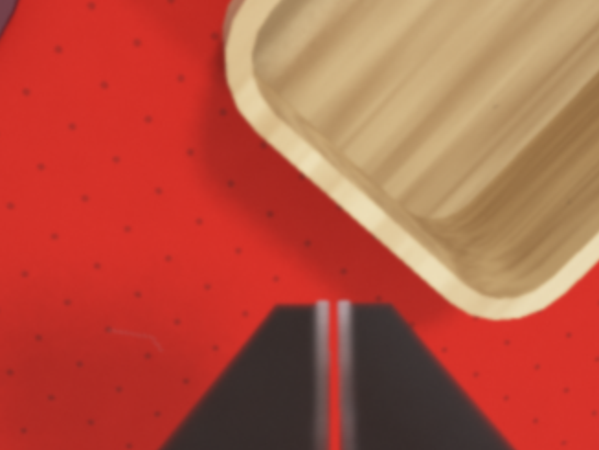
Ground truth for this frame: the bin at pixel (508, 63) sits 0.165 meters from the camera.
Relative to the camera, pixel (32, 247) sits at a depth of 0.169 meters.
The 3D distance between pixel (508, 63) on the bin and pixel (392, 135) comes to 0.029 meters.
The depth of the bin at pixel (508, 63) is 0.165 meters.
